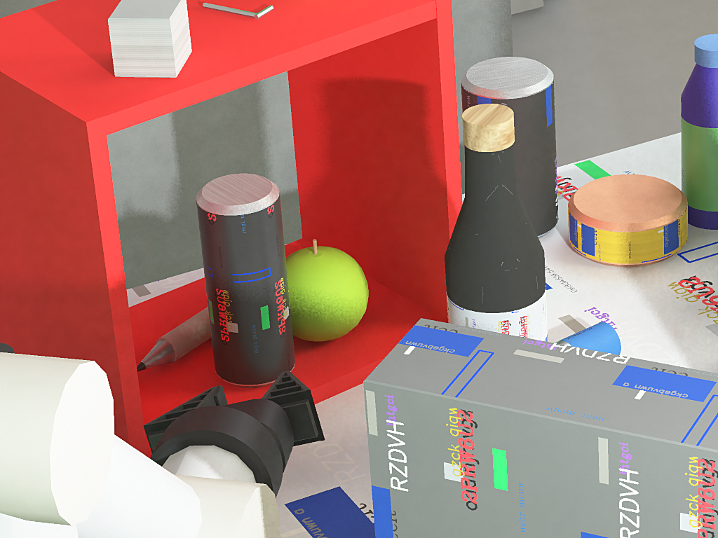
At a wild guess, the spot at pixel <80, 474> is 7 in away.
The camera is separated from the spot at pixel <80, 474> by 43.2 in.
